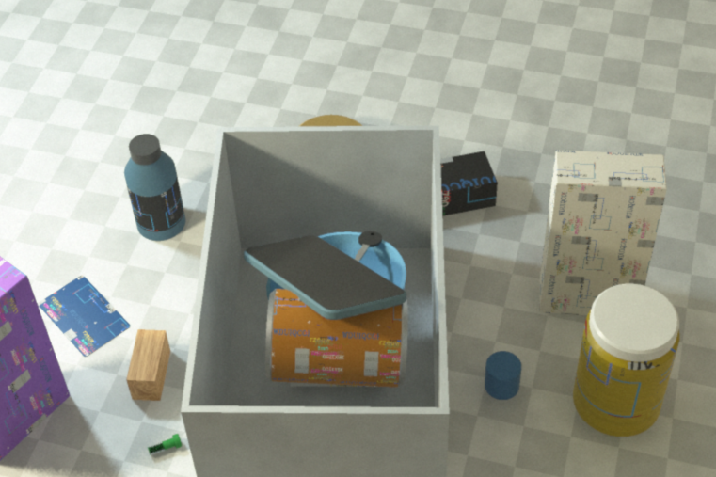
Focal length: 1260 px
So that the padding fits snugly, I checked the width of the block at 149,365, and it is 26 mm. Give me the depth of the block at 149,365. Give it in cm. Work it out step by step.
Real size = 2.6 cm (as stated)
Opposite edges: (130, 361), (166, 368)
Size in the image = √((166 − 130)² + (368 − 361)²) = 37 px
Depth = focal length × real size / size in the image = 1260 × 2.6 / 37 = 88.5 cm
